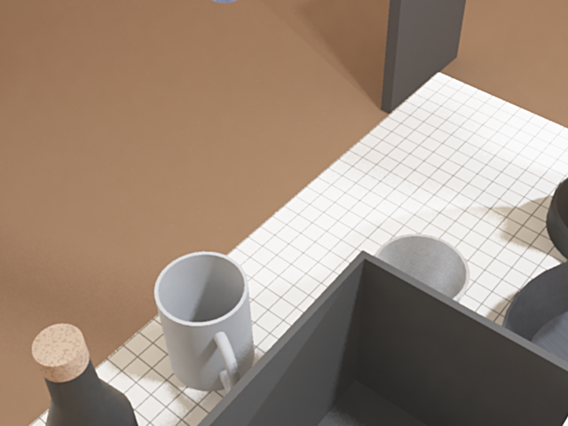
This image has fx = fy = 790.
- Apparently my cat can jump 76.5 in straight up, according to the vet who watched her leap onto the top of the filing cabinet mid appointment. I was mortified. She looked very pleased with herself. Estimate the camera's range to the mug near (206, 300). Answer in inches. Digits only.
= 28.8
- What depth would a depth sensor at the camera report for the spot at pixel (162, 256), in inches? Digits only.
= 75.8
